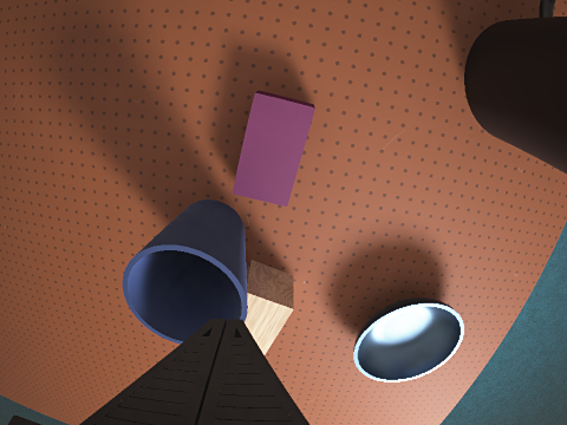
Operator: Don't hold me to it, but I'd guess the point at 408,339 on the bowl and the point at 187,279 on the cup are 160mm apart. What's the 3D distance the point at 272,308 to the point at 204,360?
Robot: approximately 139mm
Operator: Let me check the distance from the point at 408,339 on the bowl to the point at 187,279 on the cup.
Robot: approximately 197mm
